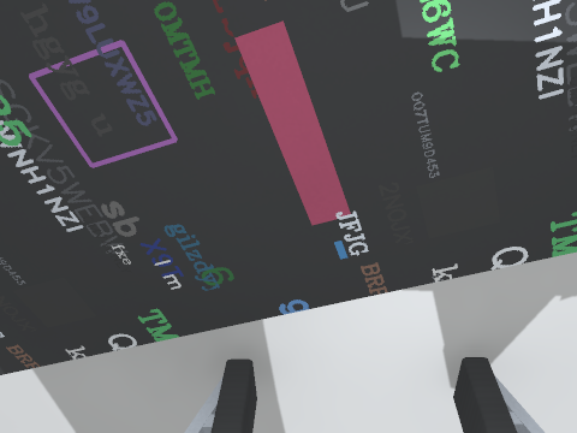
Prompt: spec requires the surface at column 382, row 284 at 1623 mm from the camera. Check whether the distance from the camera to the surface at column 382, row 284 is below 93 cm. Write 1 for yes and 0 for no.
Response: 1

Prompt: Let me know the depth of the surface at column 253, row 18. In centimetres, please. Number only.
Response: 7.1

